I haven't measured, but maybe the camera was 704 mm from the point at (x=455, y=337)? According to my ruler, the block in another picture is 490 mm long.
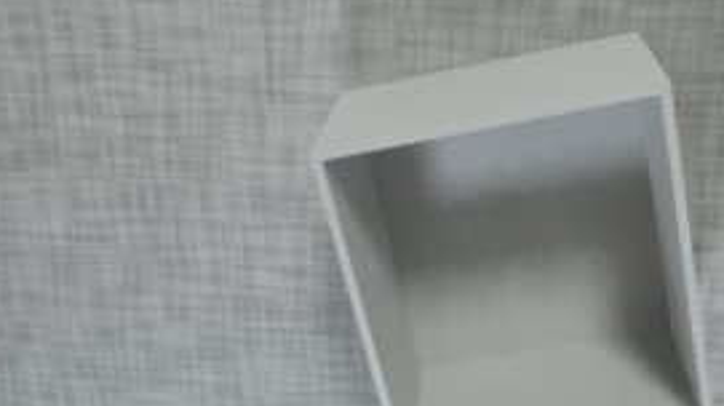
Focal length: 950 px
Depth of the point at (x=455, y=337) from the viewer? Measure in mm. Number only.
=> 360
